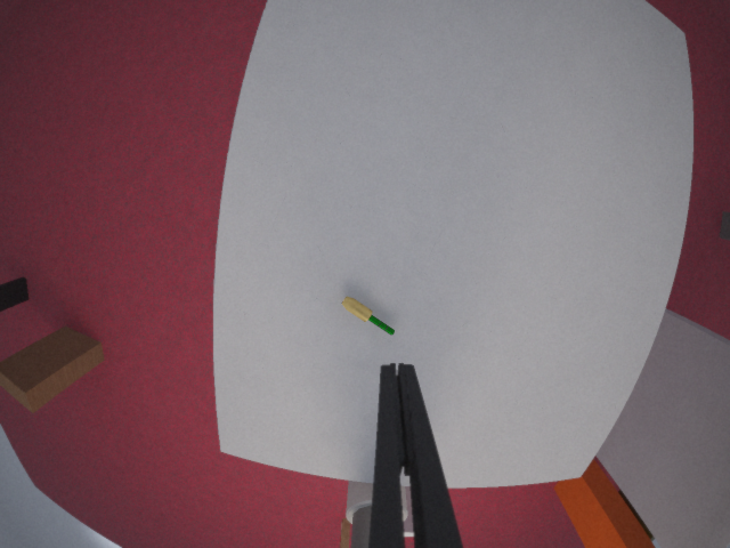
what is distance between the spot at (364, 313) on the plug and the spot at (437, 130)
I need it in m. 0.185 m
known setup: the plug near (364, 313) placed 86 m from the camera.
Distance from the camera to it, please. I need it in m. About 0.295 m, going by the photo. Is 86 m a typo?
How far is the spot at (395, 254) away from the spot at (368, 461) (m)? 0.268 m
